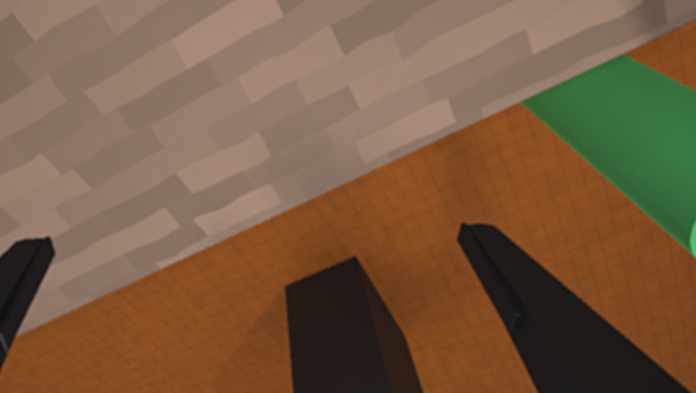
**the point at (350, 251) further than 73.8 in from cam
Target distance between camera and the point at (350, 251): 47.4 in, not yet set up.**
no

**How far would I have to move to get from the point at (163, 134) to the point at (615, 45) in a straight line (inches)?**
about 10.2 in

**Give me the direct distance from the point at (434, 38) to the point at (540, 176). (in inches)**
about 51 in

